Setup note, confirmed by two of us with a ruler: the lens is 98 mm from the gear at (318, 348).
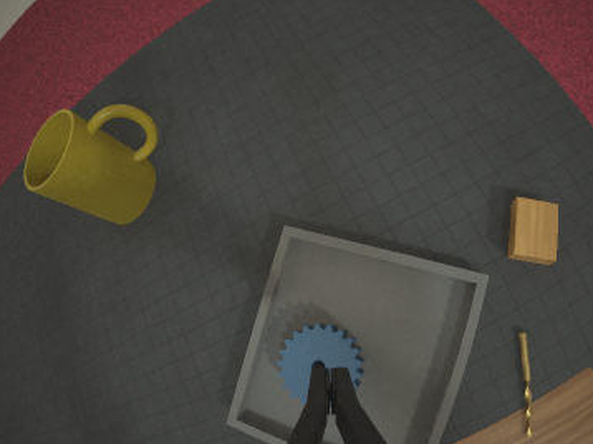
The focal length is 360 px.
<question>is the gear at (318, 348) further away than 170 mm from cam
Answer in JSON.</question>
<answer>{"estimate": false}</answer>
